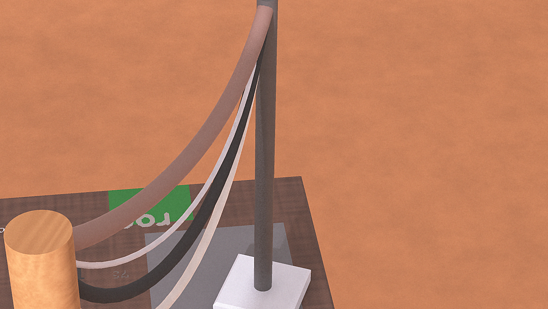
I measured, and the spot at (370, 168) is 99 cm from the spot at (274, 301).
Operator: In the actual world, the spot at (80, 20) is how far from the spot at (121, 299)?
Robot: 157.5 cm
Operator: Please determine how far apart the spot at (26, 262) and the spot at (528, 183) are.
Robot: 139.1 cm
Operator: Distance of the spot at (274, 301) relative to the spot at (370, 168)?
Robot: 99 cm
